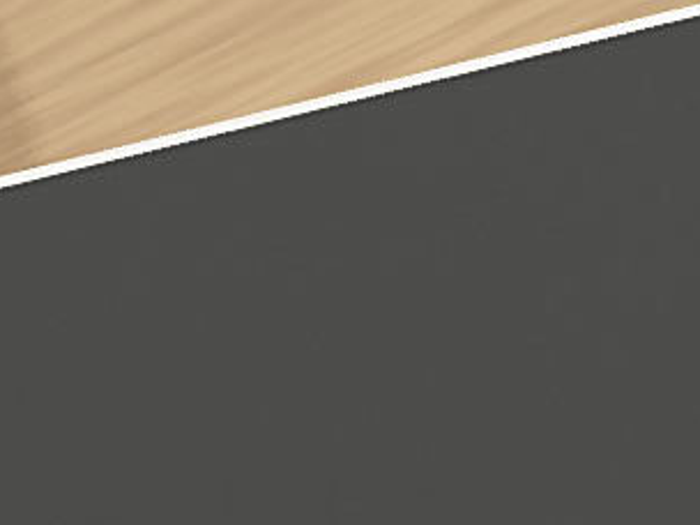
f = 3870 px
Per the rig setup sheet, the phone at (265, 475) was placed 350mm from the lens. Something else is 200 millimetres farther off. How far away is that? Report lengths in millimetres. 550 millimetres
